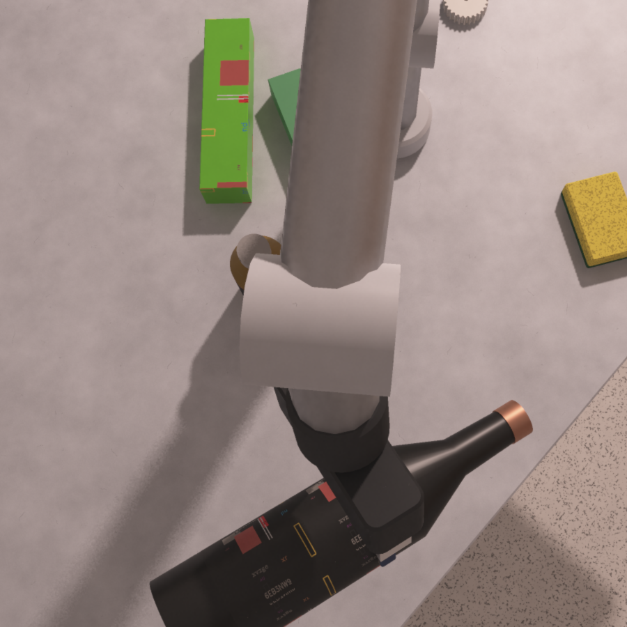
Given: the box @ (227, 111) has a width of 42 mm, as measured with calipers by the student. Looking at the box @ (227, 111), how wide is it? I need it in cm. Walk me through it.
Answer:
Actual size ≈ 4.2 cm (from the question)
No estimate is needed, so the answer is 4.2 cm.
